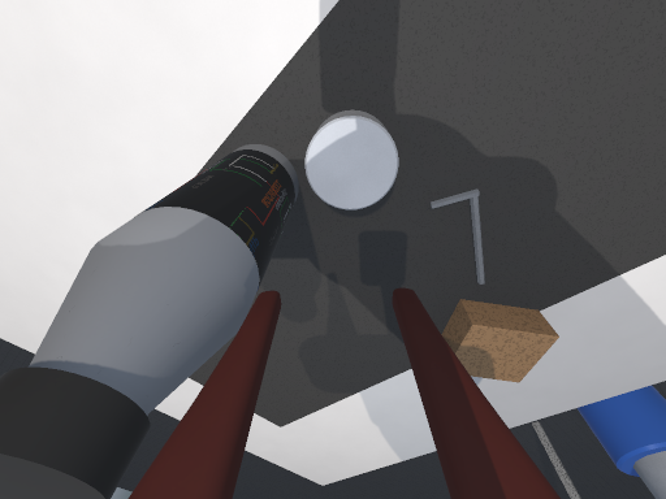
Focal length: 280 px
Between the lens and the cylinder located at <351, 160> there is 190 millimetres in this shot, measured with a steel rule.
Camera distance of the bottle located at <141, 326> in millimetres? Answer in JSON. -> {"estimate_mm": 83}
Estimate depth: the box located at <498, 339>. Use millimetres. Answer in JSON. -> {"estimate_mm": 275}
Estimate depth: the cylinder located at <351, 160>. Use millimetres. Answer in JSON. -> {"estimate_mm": 190}
